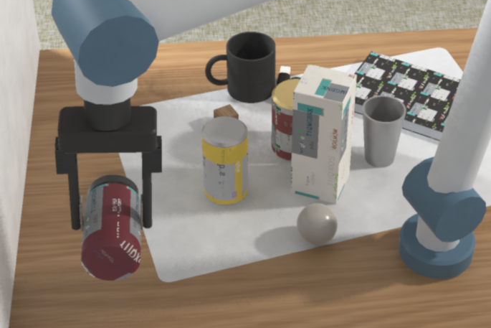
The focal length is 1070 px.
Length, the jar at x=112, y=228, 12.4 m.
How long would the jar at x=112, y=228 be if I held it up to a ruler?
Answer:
I think there's been a mix-up: it looks like 12.4 centimeters, not 12.4 m.
